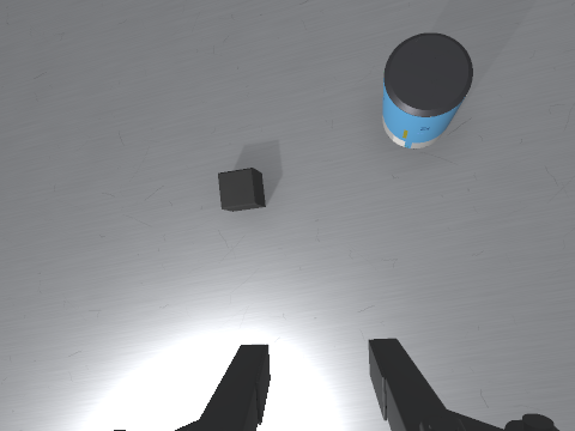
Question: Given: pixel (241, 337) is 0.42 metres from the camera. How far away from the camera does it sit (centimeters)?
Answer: 42 centimetres

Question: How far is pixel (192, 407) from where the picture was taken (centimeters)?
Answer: 42.6 centimetres

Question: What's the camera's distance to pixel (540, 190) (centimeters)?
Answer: 37.2 centimetres

